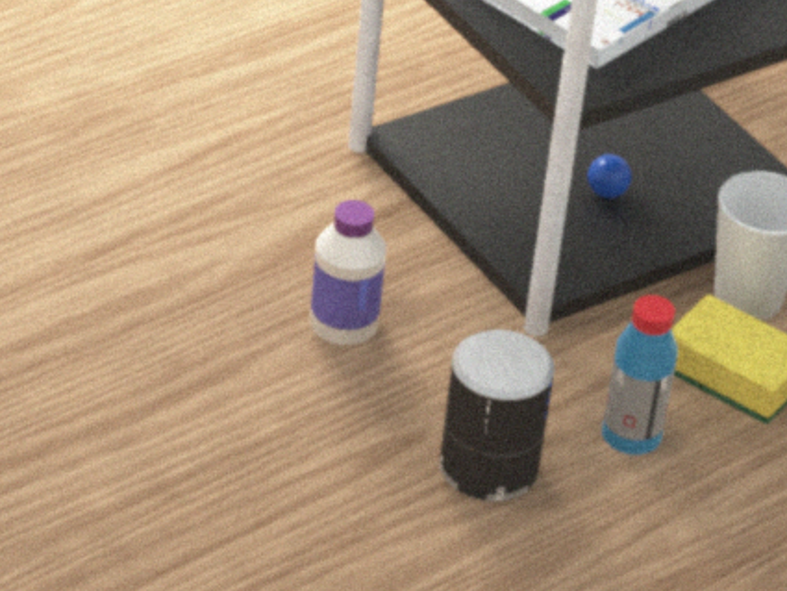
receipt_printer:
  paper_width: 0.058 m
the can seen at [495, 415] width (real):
0.07 m.
